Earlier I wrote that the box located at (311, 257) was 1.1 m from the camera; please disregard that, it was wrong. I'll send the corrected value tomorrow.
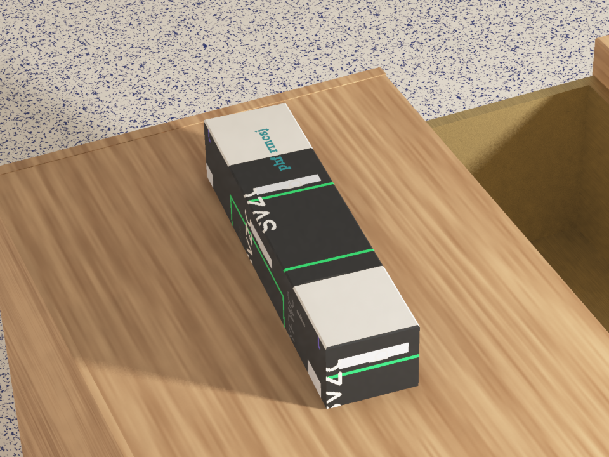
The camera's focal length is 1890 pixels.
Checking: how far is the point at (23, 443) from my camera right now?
1.124 m
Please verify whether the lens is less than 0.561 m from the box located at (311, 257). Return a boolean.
False
